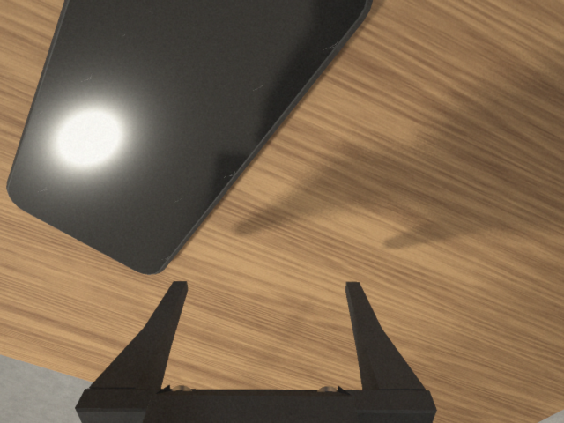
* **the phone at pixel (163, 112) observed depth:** 11.6 centimeters
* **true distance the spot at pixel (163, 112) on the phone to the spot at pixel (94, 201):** 5.1 centimeters
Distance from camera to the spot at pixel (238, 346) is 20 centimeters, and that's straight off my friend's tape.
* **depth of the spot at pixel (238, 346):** 20 centimeters
